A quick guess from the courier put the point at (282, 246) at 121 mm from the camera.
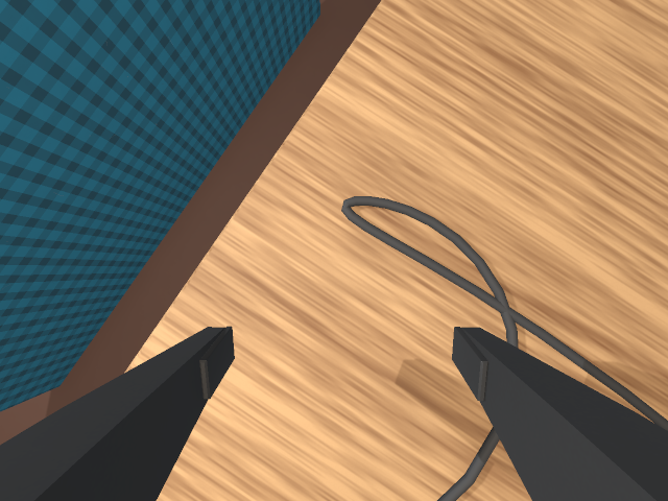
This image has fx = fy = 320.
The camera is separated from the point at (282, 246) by 163 mm.
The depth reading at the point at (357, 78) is 168 mm.
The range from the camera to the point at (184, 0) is 439 mm.
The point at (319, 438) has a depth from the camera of 157 mm.
